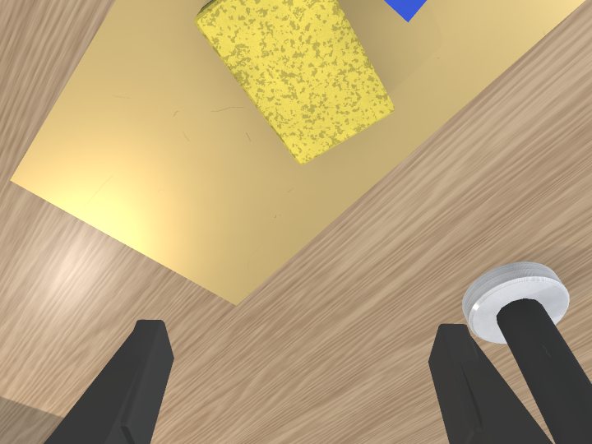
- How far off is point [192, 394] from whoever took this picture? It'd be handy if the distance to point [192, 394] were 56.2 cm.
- Estimated at 50.3 cm.
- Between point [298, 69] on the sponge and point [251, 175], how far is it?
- roughly 9.8 cm
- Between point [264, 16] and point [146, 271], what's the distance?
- 24.5 cm or so.
